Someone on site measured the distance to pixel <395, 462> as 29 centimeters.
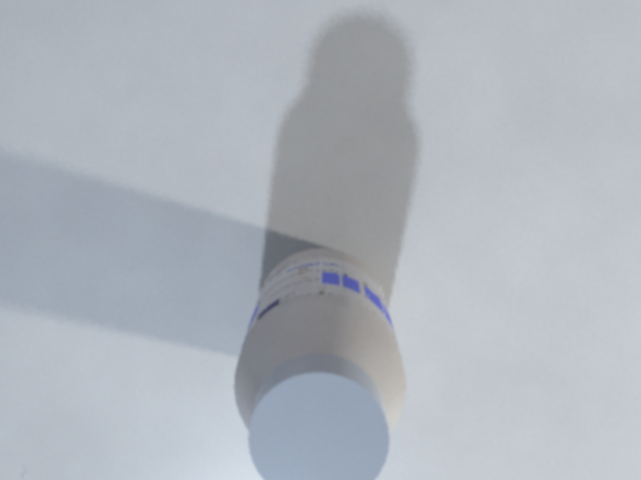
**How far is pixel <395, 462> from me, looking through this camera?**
29 centimeters

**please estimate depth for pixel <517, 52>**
about 27 centimeters

